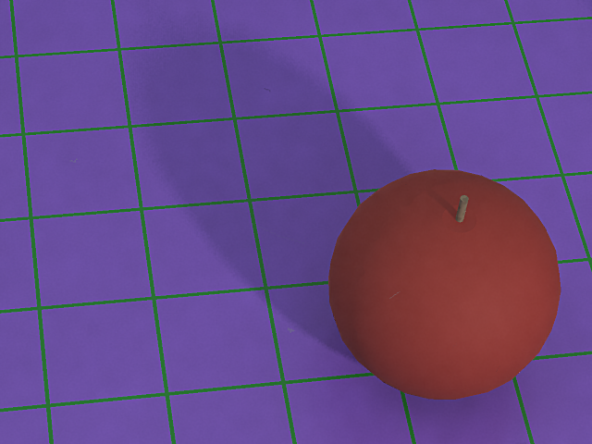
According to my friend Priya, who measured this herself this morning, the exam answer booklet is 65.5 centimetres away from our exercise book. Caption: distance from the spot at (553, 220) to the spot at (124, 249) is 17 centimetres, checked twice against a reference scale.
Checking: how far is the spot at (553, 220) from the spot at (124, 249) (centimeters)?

Based on your figure, 17 centimetres.

